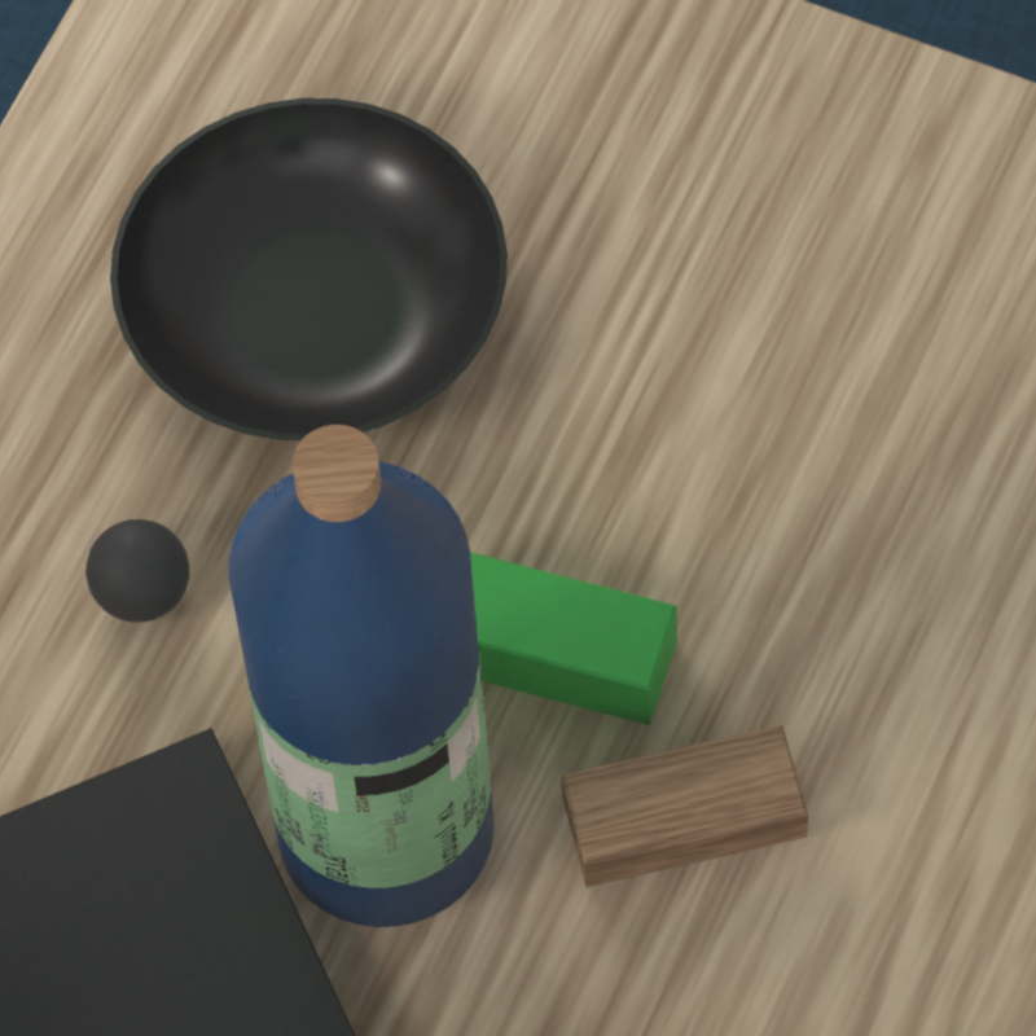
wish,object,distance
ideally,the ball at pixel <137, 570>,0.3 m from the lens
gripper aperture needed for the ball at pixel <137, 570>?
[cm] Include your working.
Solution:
Distance from the camera ≈ 198.2 cm
Edges: (86, 571), (189, 571)
Size in pixels = 189 − 86 = 103 px
Focal length ≈ 4850 px
Physical size = distance from the camera × size in pixels ÷ focal length = 198.2 × 103 ÷ 4850 = 4.2 cm
